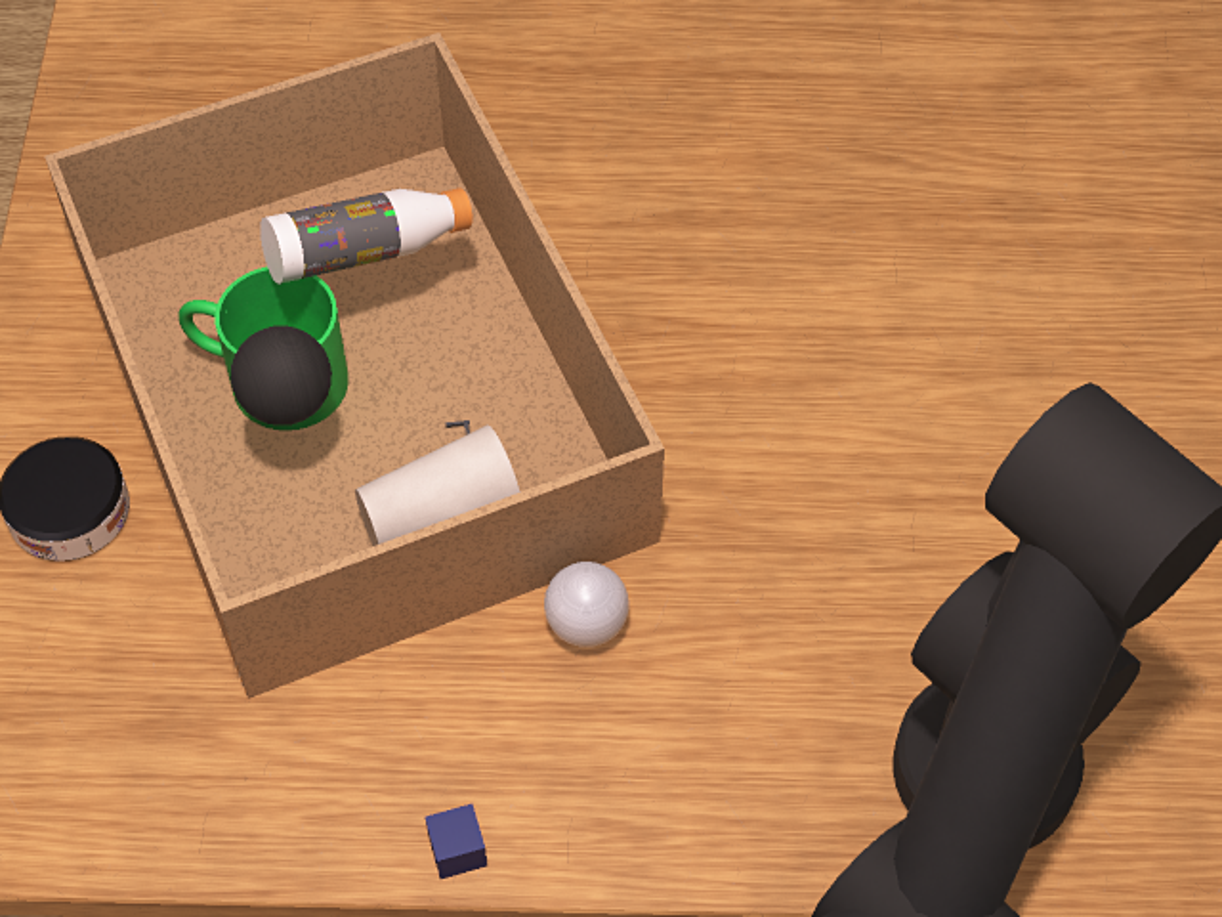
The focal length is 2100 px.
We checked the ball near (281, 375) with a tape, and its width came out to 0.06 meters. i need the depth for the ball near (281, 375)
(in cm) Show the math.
Real size ≈ 6.0 cm (given)
Endpoints: (245, 340), (316, 410)
Size in pixels = √((316 - 245)² + (410 - 340)²) = 100 px
Distance from the camera = focal length · real size / size in pixels = 2100 · 6.0 / 100 = 126.0 cm
